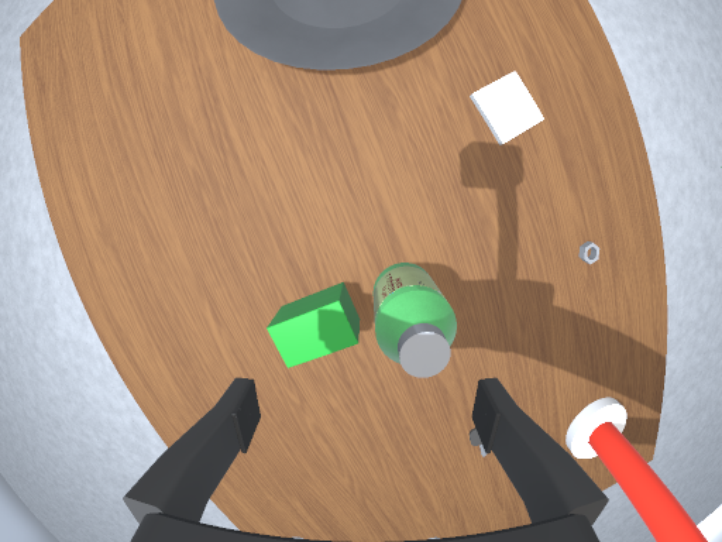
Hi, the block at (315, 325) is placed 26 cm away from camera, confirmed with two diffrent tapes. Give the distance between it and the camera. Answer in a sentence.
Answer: Relative to the camera, the block at (315, 325) sits at a depth of 26 cm.
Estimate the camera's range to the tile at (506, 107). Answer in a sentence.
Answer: The distance between the lens and the tile at (506, 107) is 25.9 cm.
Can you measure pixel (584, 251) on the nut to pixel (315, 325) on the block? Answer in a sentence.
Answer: From pixel (584, 251) on the nut to pixel (315, 325) on the block it is 26 cm.
